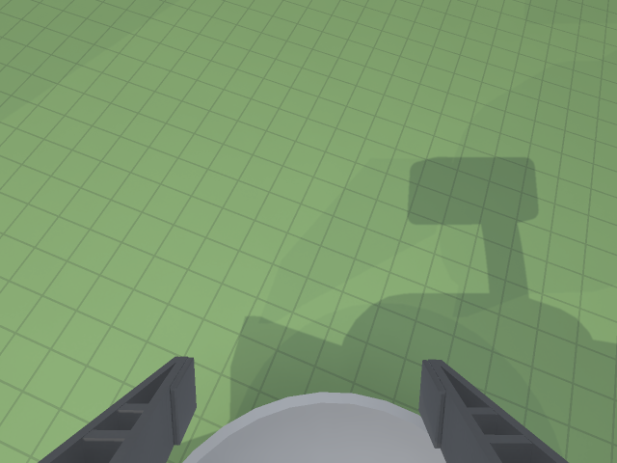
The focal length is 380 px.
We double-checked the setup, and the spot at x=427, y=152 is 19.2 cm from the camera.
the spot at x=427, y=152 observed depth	19.2 cm
